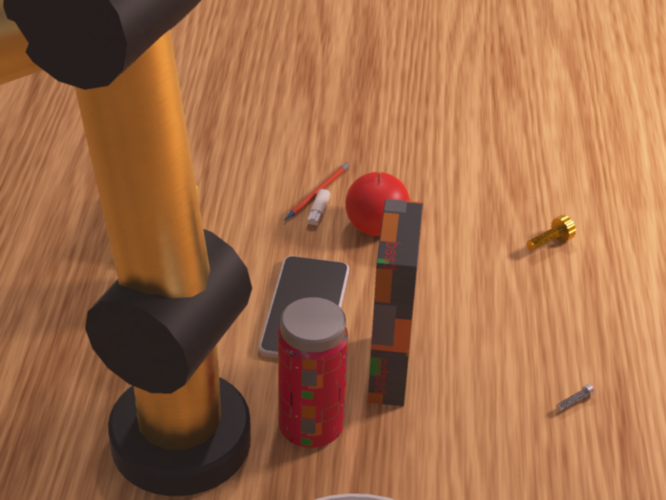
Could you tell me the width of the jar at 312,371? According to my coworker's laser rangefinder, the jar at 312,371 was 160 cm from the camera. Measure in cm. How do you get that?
Distance from the camera ≈ 160.0 cm (from the question)
Edge pixels: (278, 372), (346, 372)
Size in the image = 346 - 278 = 68 px
Focal length ≈ 1260 px
True size = distance from the camera · size in the image / focal length = 160.0 · 68 / 1260 = 8.6 cm
